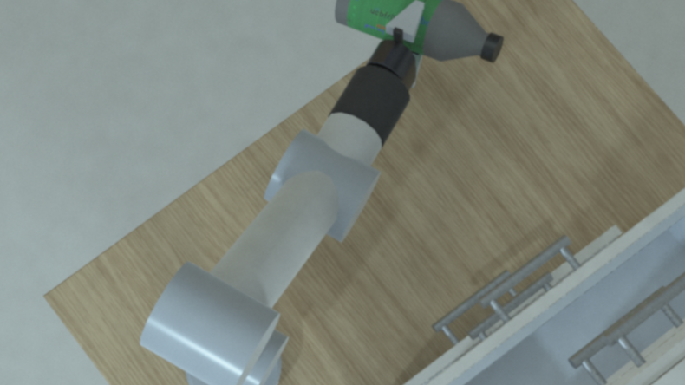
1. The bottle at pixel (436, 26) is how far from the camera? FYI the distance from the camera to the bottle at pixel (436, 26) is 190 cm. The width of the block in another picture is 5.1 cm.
190 cm.
